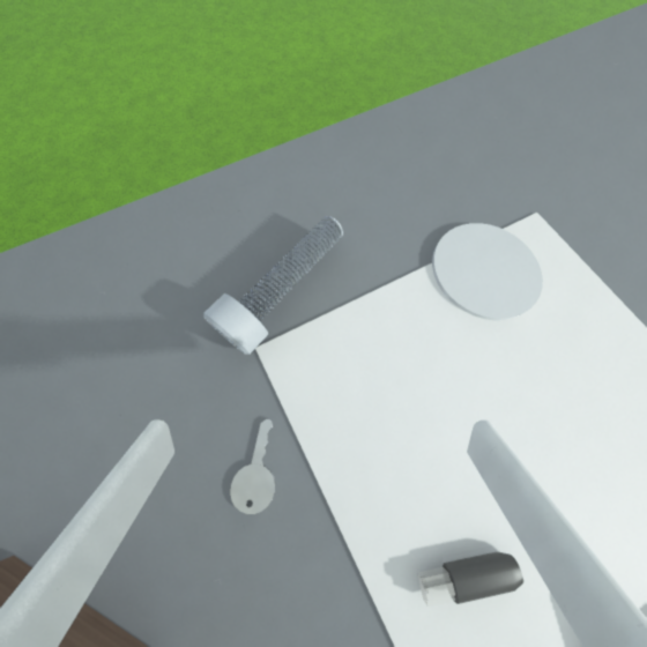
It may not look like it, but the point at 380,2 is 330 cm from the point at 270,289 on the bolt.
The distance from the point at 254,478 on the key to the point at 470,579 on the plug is 15.8 cm.
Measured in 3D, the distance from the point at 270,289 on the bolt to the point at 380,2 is 330 cm.
